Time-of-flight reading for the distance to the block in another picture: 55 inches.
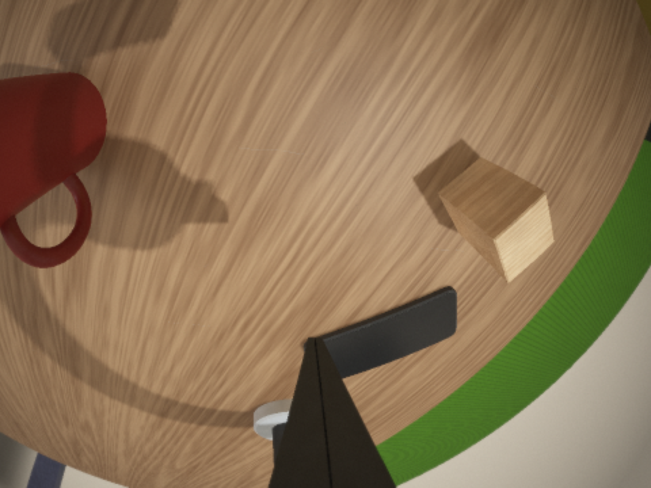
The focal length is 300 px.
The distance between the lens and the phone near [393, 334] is 10 inches.
